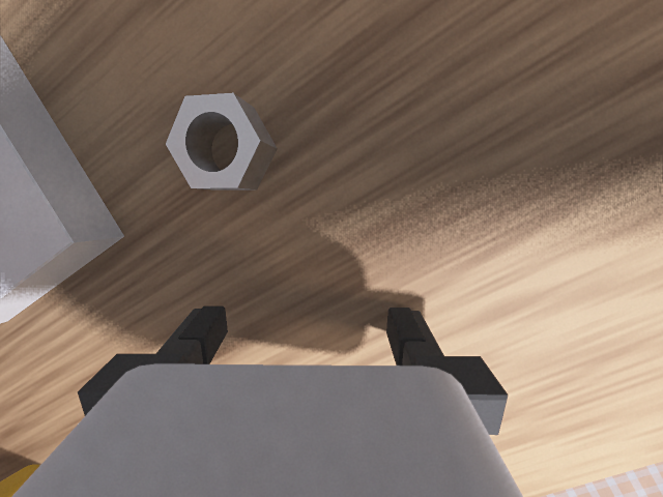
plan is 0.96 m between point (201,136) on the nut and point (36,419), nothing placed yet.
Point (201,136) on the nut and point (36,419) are 0.223 m apart.
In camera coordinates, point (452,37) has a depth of 0.126 m.
